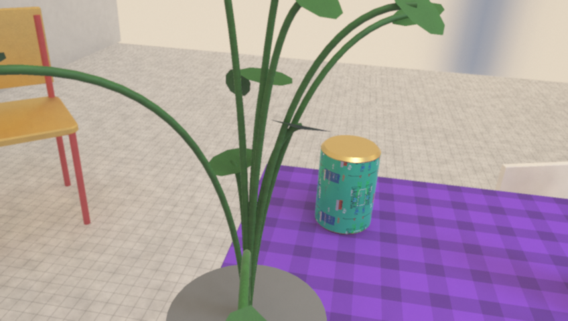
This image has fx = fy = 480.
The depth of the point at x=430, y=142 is 303 cm.
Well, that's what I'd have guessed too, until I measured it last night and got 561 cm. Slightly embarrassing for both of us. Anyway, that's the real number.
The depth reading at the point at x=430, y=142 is 561 cm.
